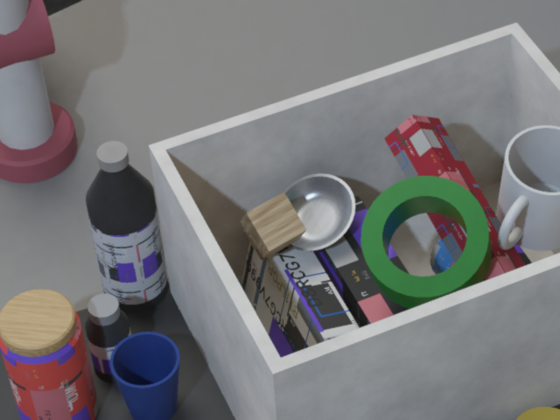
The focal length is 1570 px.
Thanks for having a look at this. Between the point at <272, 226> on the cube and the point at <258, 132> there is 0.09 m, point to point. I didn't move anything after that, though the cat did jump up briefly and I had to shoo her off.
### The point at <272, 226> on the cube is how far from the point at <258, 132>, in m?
0.09 m

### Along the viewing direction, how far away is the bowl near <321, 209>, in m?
1.47 m

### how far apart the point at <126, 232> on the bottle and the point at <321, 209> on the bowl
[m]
0.18 m

